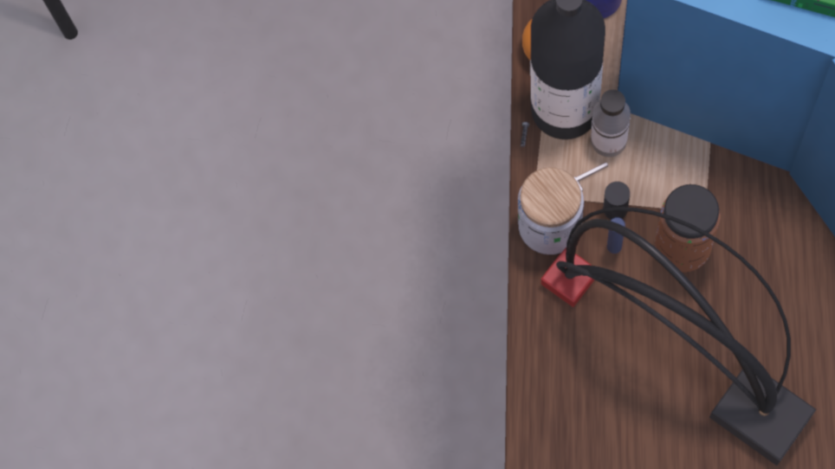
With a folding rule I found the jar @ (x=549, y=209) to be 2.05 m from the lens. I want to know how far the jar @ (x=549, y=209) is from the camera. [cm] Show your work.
Depth ≈ 205.0 cm (as stated)
No estimate is needed, so the answer is 205.0 cm.
